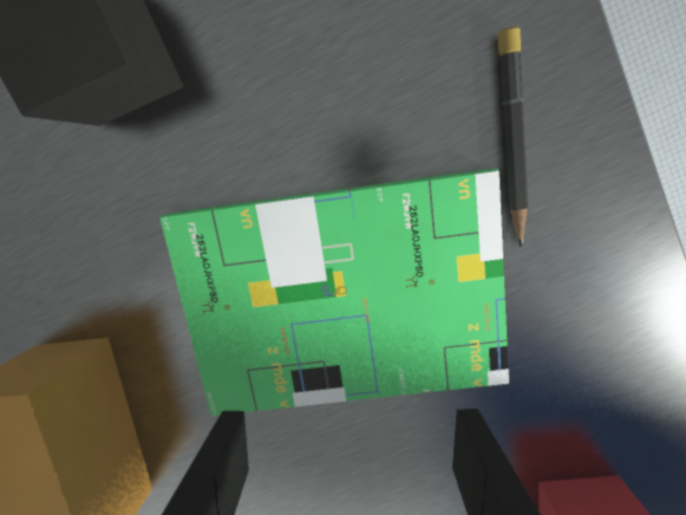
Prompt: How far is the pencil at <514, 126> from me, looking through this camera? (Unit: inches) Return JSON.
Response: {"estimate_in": 8.3}

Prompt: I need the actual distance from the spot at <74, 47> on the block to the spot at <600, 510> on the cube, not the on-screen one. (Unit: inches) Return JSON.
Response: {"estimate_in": 14.7}

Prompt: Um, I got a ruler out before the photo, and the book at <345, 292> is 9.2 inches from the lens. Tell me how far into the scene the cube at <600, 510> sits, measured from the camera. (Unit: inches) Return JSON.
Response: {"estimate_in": 9.6}

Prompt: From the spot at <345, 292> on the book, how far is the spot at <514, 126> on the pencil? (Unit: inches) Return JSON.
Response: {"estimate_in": 5}

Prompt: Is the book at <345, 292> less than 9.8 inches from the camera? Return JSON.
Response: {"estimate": true}

